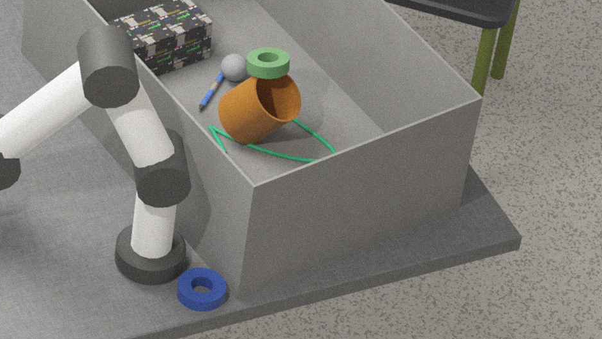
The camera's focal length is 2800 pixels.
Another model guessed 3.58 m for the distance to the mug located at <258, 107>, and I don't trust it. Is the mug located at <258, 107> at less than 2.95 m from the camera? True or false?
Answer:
False.
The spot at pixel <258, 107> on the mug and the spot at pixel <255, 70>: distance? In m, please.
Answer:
0.05
